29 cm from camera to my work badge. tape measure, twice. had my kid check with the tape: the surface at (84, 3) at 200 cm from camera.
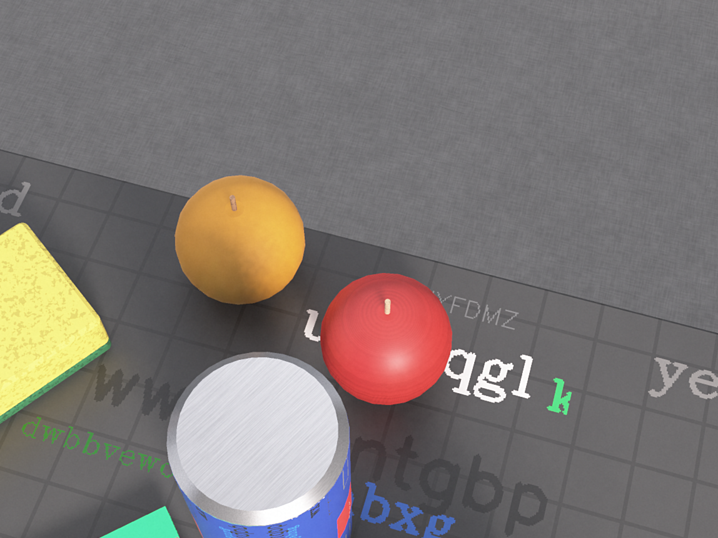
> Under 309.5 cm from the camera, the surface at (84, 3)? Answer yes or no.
yes
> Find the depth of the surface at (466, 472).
62.7 cm
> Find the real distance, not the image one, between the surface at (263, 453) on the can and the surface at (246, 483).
1.5 cm
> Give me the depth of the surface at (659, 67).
192.9 cm
